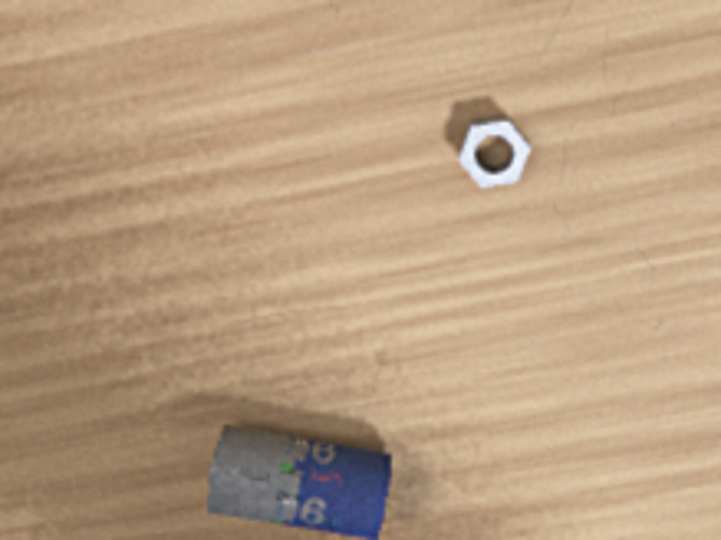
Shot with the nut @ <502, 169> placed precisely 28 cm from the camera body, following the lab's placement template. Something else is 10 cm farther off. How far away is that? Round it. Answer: 38 cm
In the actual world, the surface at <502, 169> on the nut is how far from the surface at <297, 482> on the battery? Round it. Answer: 9 cm
